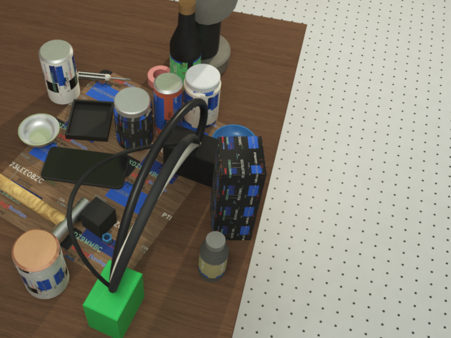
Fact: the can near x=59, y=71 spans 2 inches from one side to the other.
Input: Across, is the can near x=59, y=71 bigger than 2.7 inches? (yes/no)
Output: No
